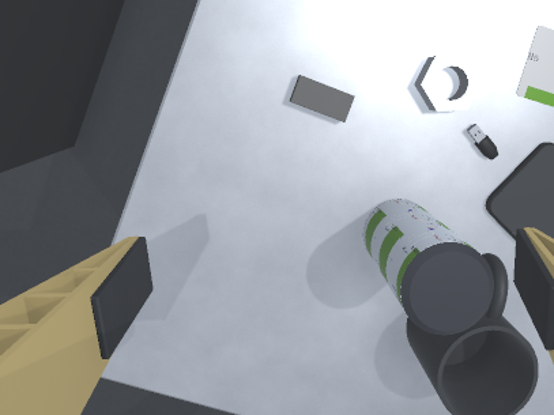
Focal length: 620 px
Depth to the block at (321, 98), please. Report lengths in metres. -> 0.426 m
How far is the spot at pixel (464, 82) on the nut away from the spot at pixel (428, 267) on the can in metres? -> 0.166 m
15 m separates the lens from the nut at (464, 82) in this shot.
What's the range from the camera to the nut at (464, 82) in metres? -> 15 m can't be right. It looks like about 0.429 m.
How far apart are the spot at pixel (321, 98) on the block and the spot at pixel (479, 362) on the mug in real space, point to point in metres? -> 0.233 m
